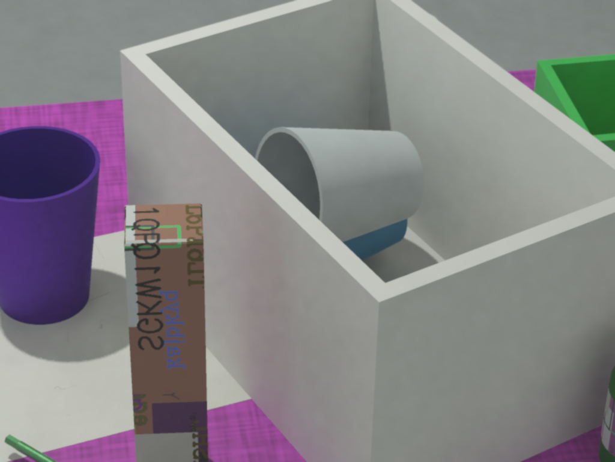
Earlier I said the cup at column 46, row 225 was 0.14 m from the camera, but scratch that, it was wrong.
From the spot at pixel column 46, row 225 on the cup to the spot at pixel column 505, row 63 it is 1.955 m.
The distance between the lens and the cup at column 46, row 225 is 1.113 m.
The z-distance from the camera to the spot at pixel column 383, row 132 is 1.128 m.
